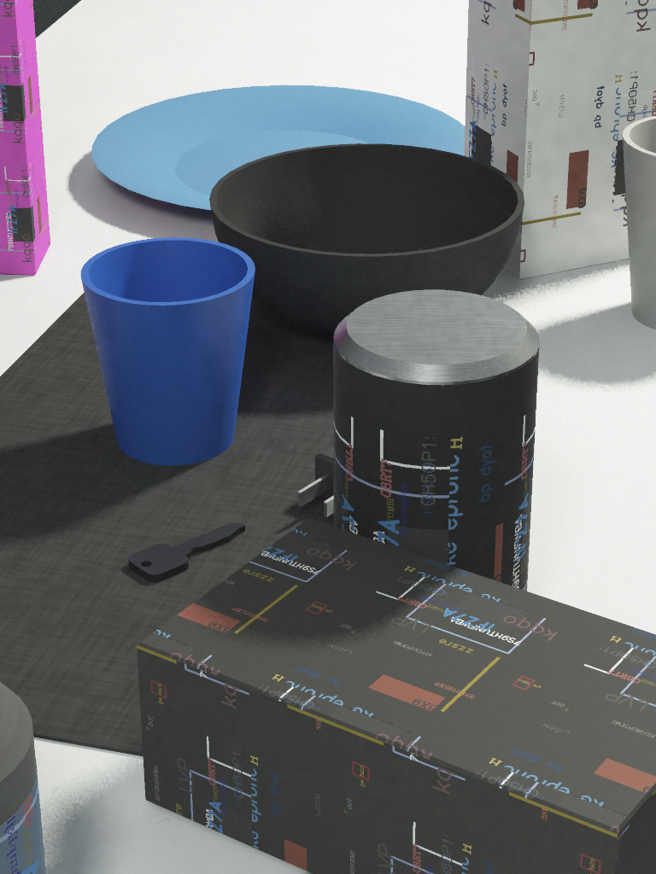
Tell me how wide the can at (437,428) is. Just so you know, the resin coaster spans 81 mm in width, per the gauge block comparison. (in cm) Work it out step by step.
Distance from the camera ≈ 64.7 cm
Opposite edges: (333, 433), (534, 443)
Apparent size = √((534 − 333)² + (443 − 433)²) = 201 px
Focal length ≈ 2000 px
Real size = distance from the camera × apparent size ÷ focal length = 64.7 × 201 ÷ 2000 = 6.5 cm
